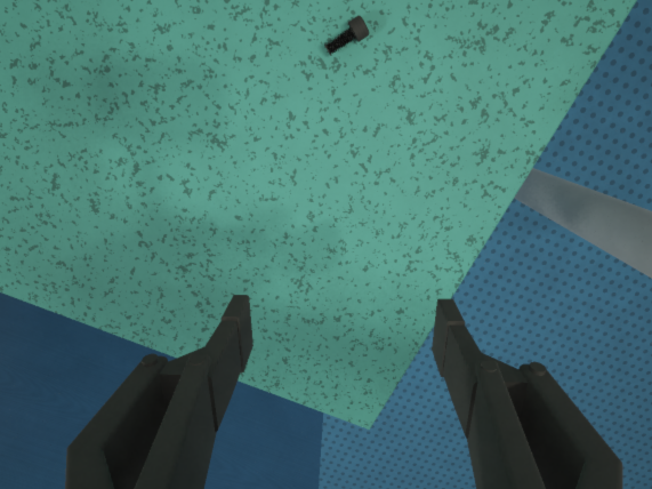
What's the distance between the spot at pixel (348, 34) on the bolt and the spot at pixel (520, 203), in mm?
I get 1141 mm.

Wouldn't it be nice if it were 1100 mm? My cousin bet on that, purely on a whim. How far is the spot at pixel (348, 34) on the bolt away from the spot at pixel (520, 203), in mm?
They're about 1141 mm apart.

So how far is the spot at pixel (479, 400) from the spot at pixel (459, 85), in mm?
The distance is about 256 mm.

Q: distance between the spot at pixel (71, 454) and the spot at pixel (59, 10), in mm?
331 mm or so.

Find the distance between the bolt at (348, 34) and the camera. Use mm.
Around 276 mm.

